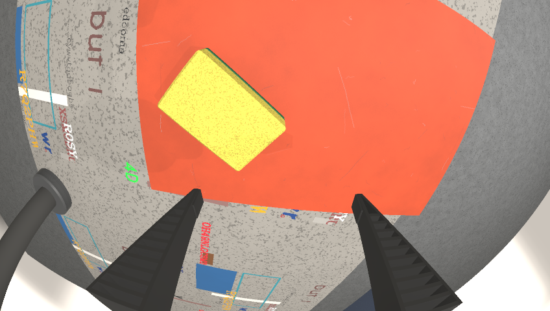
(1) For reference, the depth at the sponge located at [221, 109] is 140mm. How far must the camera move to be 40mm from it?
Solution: That would be 100mm.
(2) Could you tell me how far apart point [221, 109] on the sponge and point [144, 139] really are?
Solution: A straight line from point [221, 109] on the sponge to point [144, 139] would be 86mm long.
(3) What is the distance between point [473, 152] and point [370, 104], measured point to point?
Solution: The segment joining point [473, 152] and point [370, 104] has a length of 1352mm.
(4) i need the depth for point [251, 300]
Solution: The z-distance from the camera to point [251, 300] is 336mm.
